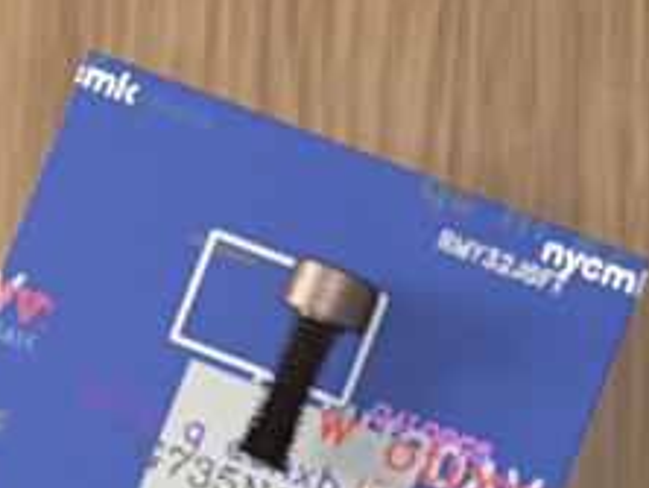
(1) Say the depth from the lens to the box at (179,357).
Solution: 7.8in
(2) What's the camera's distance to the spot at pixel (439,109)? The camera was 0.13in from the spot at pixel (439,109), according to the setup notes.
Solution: It looks closer to 10.1in, so I'd double-check that 0.13in.
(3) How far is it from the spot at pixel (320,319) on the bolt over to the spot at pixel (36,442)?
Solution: 2.7in
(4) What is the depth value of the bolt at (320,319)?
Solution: 7.2in
